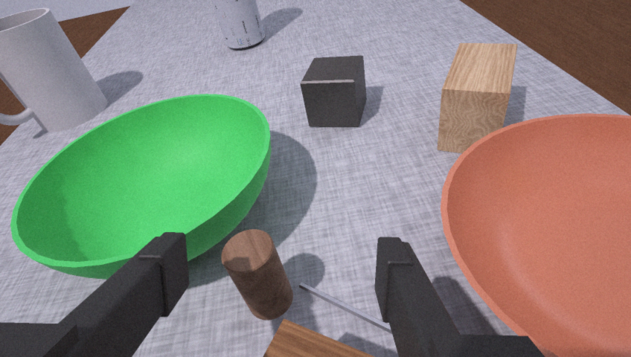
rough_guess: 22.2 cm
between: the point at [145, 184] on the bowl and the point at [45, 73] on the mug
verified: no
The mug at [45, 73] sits 34.8 cm from the camera.
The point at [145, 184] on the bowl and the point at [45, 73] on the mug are 18.5 cm apart.
